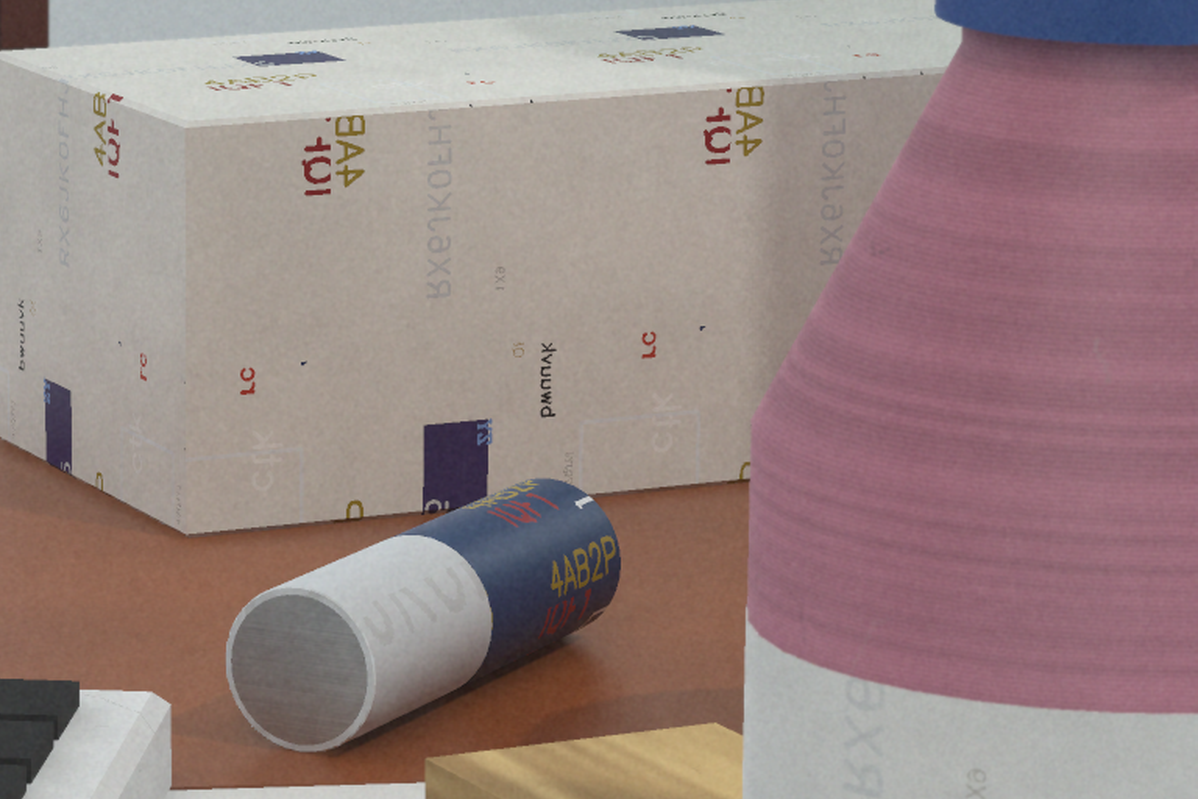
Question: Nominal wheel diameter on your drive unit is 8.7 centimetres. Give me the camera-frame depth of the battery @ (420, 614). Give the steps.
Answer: Physical span ~ 2.0 cm
Edges: (390, 539), (456, 687)
Span in pixels = sqrt((456 - 390)**2 + (687 - 539)**2) = 162 px
Focal length ~ 5970 px
Depth = focal length * physical span / span in pixels = 5970 * 2.0 / 162 = 73.7 cm
